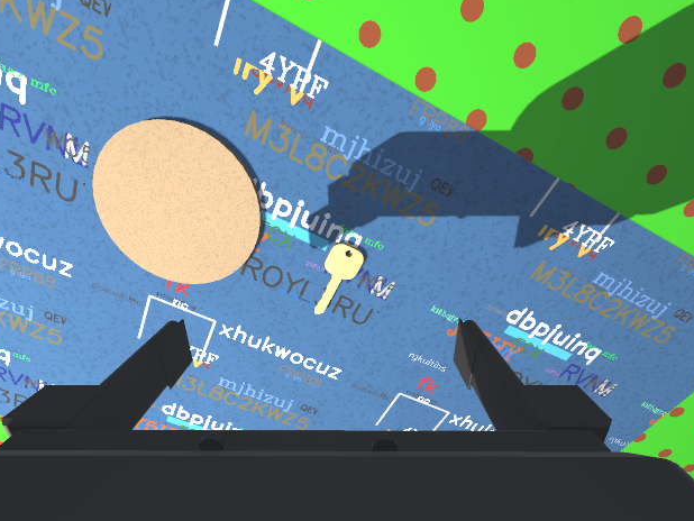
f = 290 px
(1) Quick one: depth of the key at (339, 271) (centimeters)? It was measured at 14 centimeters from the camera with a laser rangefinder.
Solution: 14 centimeters.
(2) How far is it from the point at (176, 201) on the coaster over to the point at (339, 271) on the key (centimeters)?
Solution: 7.9 centimeters.
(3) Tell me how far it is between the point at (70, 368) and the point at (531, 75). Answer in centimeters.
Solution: 27.2 centimeters.
